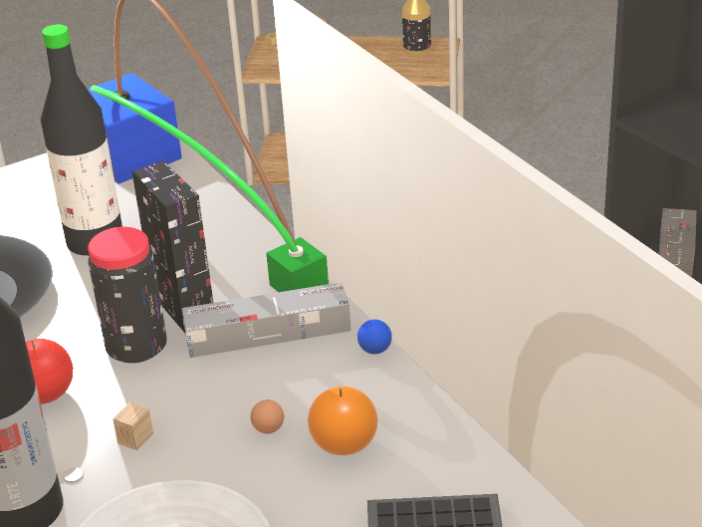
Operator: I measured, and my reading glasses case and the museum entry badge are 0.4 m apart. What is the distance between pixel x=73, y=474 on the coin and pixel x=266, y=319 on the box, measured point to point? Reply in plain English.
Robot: Around 0.29 m.
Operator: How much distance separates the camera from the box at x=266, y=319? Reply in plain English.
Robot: It's roughly 1.59 m from the lens.
